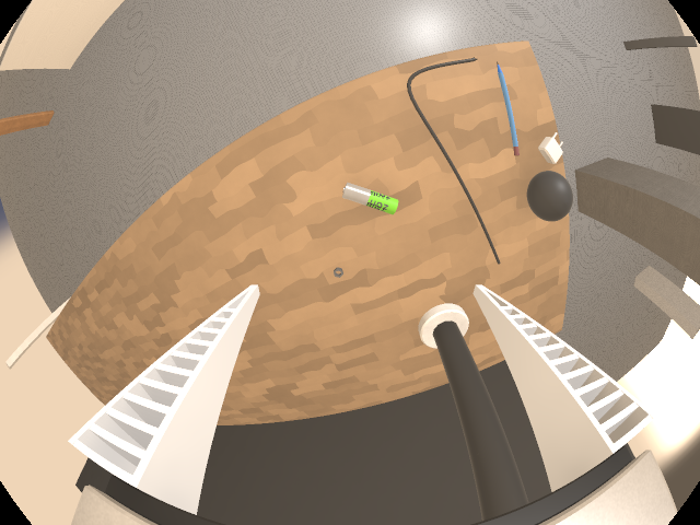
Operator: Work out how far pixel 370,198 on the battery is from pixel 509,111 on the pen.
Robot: 9.4 inches.
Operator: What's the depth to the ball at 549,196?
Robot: 10.2 inches.
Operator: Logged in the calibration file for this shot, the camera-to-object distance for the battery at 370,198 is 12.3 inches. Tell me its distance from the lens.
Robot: 12.3 inches.
